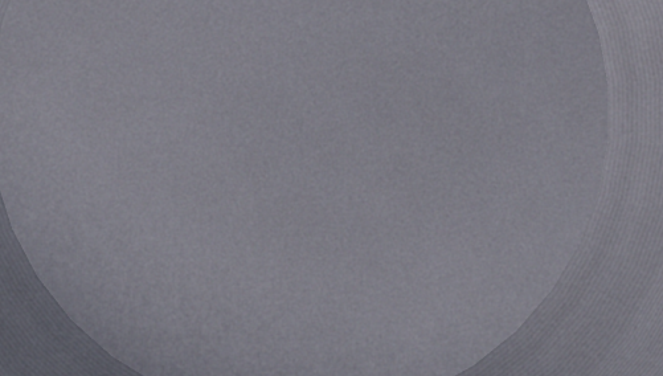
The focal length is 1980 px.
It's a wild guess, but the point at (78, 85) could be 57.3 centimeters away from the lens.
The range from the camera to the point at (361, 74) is 38.5 centimeters.
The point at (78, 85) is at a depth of 38.4 centimeters.
